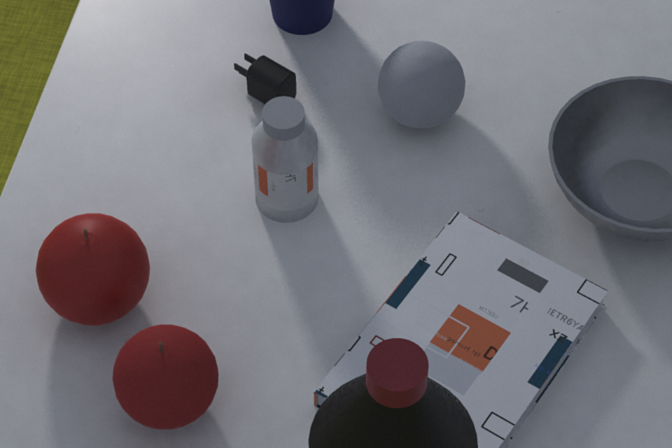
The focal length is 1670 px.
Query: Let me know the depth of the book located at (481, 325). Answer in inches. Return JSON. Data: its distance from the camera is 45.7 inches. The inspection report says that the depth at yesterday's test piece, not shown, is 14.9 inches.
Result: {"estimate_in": 45.7}
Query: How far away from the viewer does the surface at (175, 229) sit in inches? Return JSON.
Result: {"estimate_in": 48.6}
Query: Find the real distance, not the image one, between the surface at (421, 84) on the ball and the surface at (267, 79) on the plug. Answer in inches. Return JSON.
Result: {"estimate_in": 4.8}
